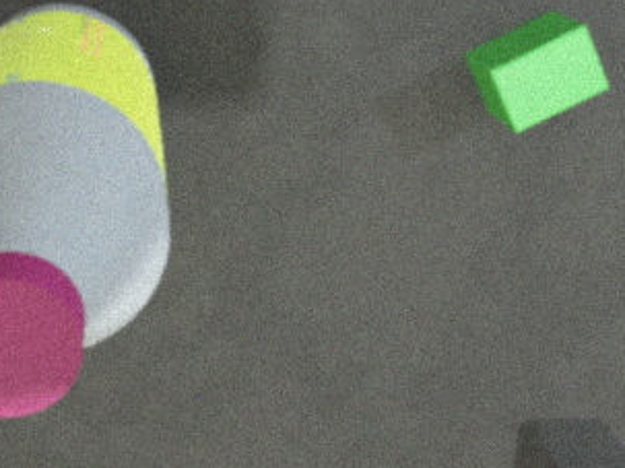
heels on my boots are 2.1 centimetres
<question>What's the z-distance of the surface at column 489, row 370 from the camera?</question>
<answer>The depth is 44.5 centimetres.</answer>
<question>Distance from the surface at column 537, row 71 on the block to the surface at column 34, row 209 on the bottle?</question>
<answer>Just about 21 centimetres.</answer>
